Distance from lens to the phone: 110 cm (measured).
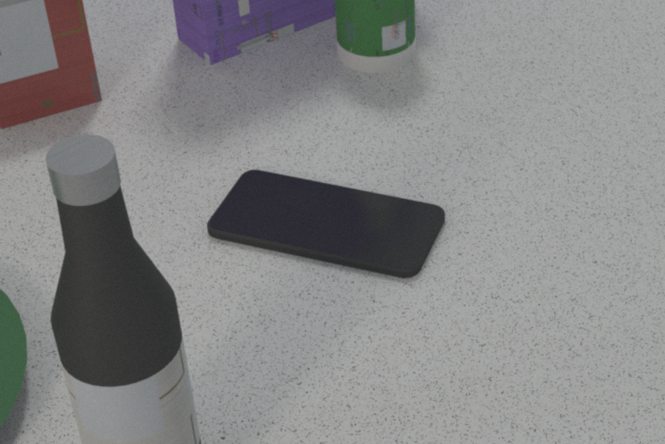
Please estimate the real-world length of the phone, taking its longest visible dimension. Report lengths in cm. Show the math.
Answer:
Depth = 110.0 cm, as given
Edge pixels: (222, 201), (433, 244)
Size in pixels = sqrt((433 - 222)**2 + (244 - 201)**2) = 215 px
Focal length ~ 1310 px
Real size = depth * size in pixels / focal length = 110.0 * 215 / 1310 = 18.1 cm
